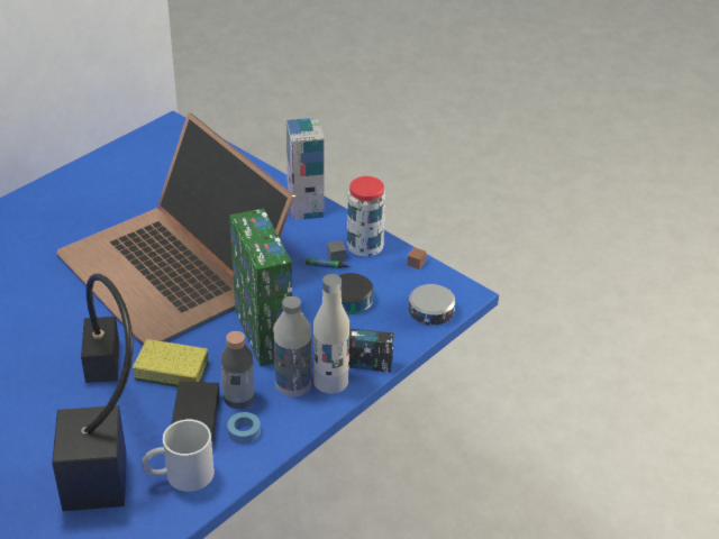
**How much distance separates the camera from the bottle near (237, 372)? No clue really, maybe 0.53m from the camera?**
About 1.96m

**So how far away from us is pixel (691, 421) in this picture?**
About 3.18m

